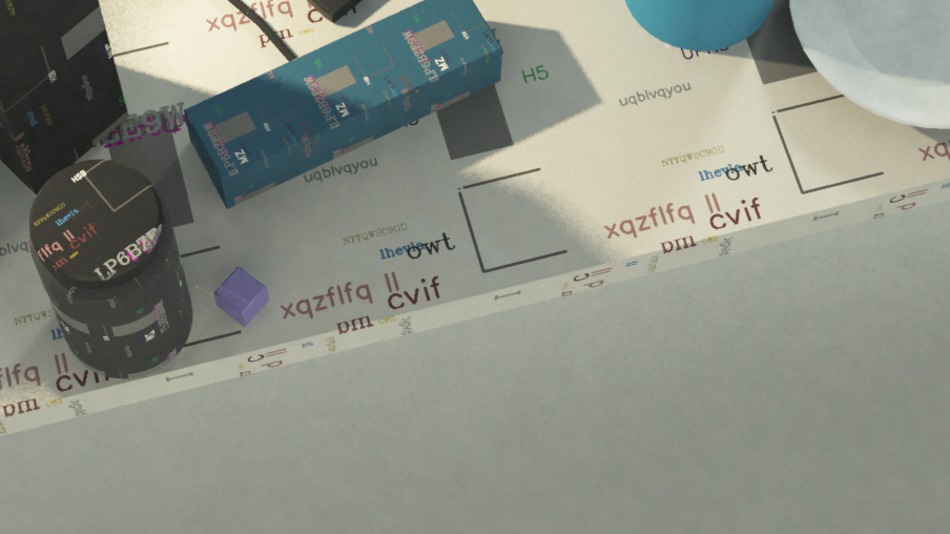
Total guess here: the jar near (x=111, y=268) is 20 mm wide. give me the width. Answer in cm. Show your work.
Distance: about 110.6 cm
Endpoints: (48, 294), (175, 243)
Apparent span = sqrt((175 - 48)^2 + (294 - 243)^2) = 137 px
Focal length: about 2230 px
Physical span = distance * apparent span / focal length = 110.6 * 137 / 2230 = 6.8 cm
